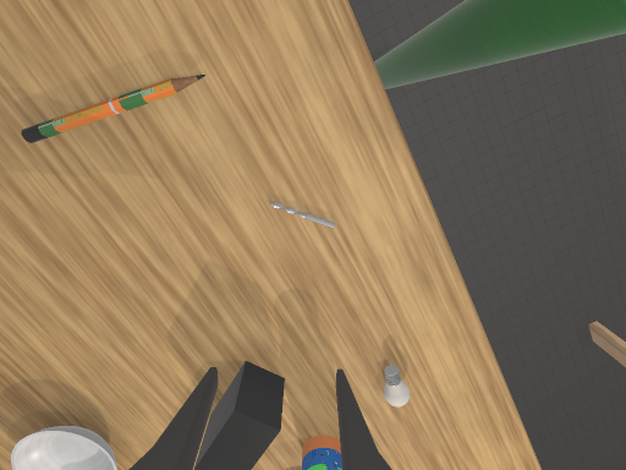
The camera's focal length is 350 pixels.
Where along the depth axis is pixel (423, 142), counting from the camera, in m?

Pixel (423, 142) has a depth from the camera of 1.135 metres.

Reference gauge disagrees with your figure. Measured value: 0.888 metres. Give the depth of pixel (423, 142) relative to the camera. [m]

Seen from the camera, pixel (423, 142) lies at a depth of 0.888 metres.

